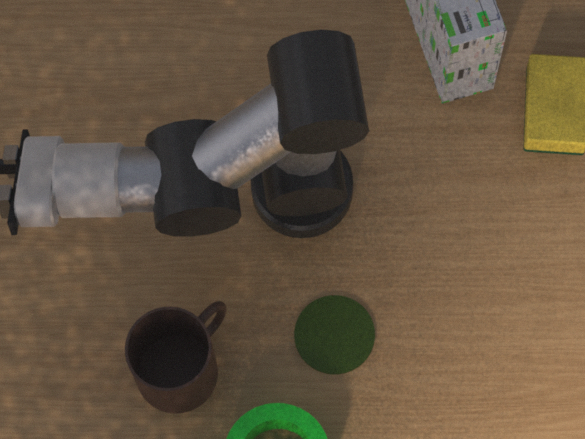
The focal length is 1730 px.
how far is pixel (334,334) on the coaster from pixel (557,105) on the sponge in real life 0.4 metres
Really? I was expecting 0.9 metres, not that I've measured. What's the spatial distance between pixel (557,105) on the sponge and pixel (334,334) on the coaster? 0.4 metres
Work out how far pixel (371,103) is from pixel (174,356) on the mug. 0.4 metres
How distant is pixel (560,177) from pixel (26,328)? 0.6 metres
